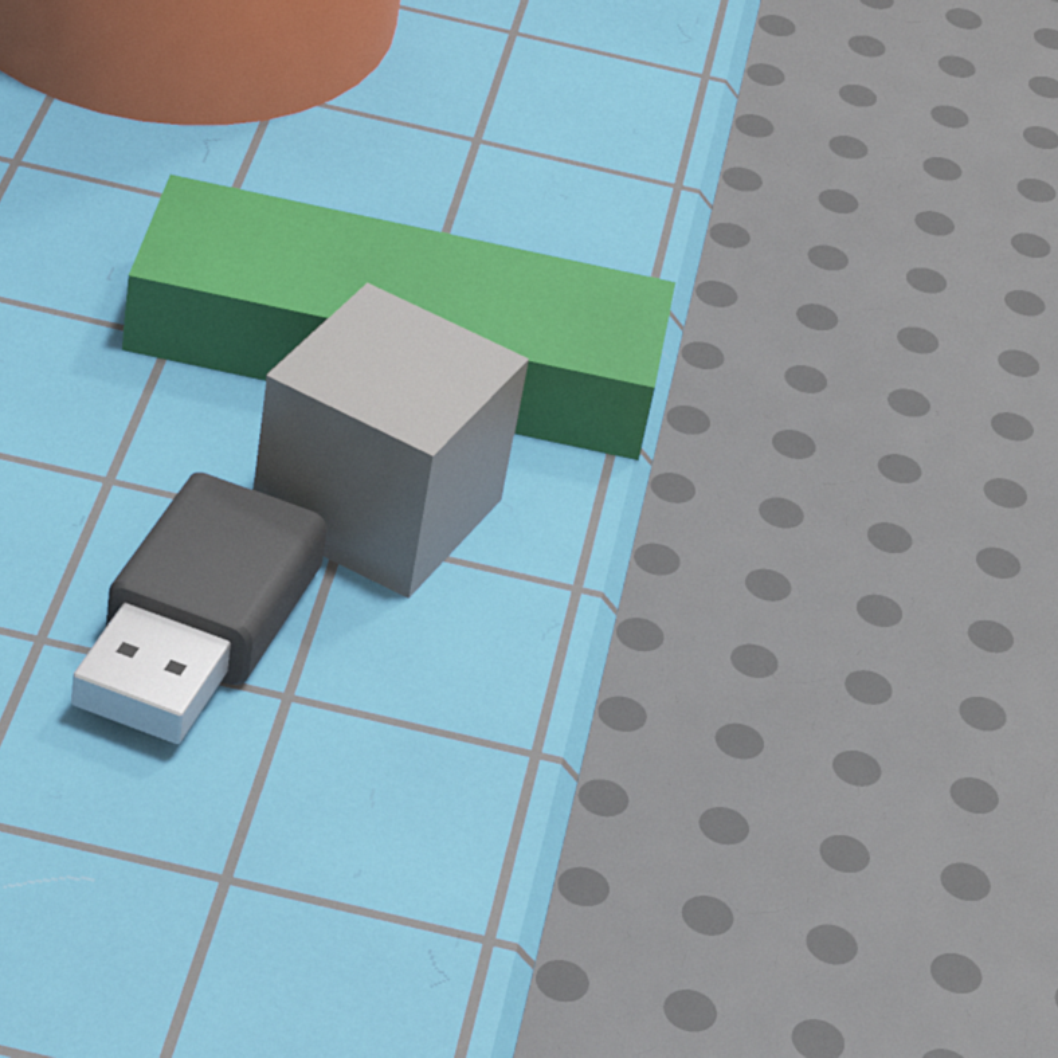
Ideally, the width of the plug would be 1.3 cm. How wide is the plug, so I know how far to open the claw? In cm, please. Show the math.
Depth ≈ 33.6 cm
Opposite edges: (125, 564), (264, 654)
Size in the image = sqrt((264 - 125)^2 + (654 - 564)^2) = 166 px
Focal length ≈ 3290 px
Actual size = depth * size in the image / focal length = 33.6 * 166 / 3290 = 1.7 cm
